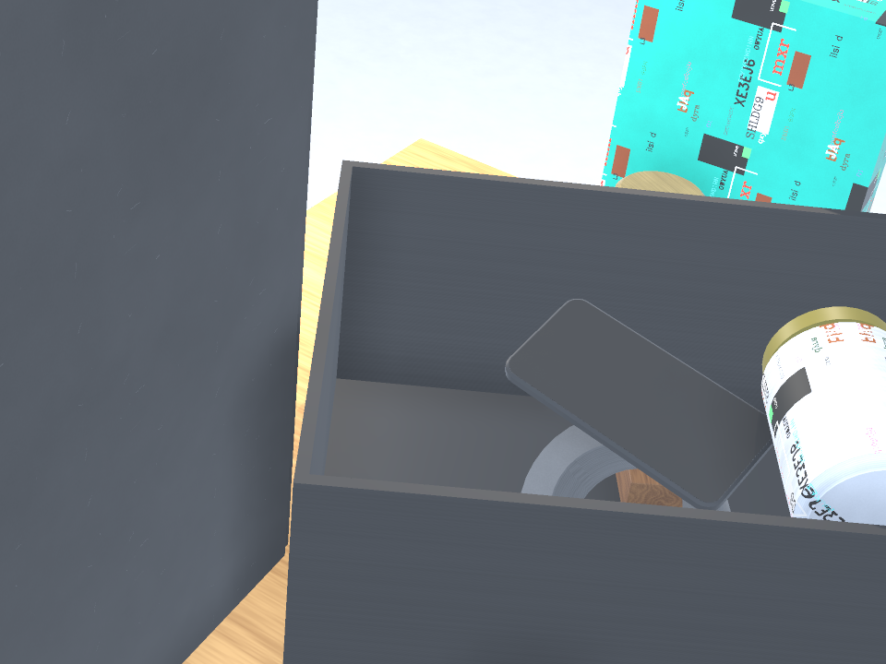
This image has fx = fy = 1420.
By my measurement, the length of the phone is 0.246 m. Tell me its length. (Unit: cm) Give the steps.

True span: about 24.6 cm (given)
Answer: 24.6 cm
